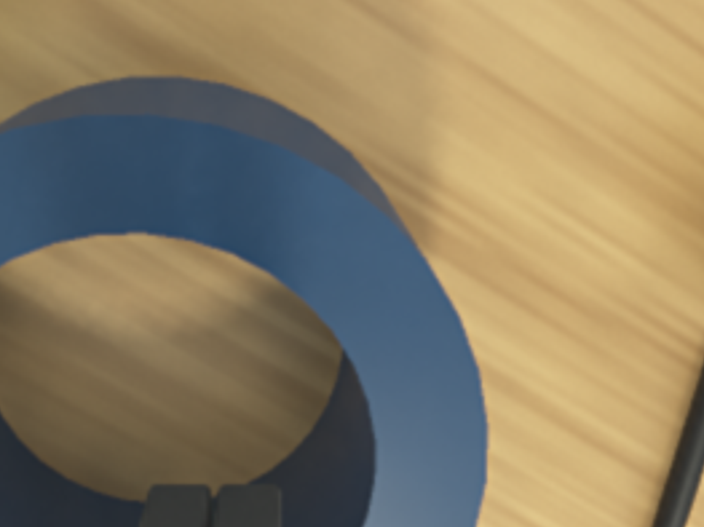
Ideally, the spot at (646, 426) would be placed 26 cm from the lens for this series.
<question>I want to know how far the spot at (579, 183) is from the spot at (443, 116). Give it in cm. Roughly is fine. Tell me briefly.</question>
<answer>As the crow flies, the spot at (579, 183) to the spot at (443, 116) is 3 cm.</answer>
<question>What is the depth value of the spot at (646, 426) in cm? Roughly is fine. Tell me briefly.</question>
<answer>The camera is separated from the spot at (646, 426) by 20 cm.</answer>
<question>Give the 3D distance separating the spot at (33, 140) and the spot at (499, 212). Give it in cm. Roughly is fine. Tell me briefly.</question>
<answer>From the spot at (33, 140) to the spot at (499, 212) it is 10 cm.</answer>
